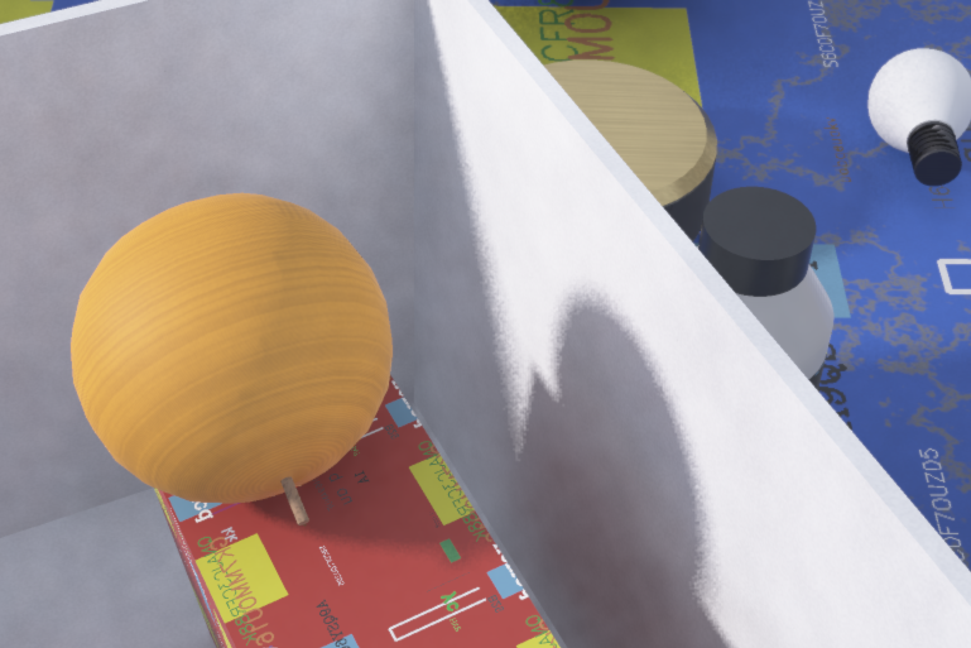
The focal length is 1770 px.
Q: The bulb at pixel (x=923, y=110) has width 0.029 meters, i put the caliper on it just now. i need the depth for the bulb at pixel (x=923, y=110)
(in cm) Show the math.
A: Physical span = 2.9 cm (given)
Opposite edges: (867, 103), (967, 125)
Span in the image = sqrt((967 - 867)^2 + (125 - 103)^2) = 102 px
Distance from the camera = focal length * physical span / span in the image = 1770 * 2.9 / 102 = 50.3 cm
